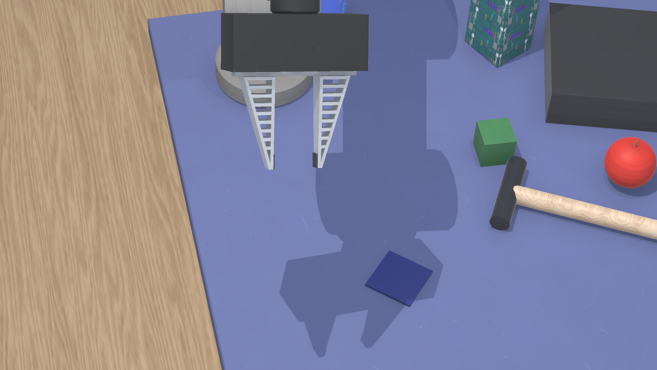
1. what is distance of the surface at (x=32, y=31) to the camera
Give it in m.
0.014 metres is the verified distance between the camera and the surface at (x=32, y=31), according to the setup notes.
About 3.24 metres, going by the photo. Is 0.014 metres a typo?
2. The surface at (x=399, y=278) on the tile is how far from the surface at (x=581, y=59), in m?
0.44 metres
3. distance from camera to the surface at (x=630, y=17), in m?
2.21 metres
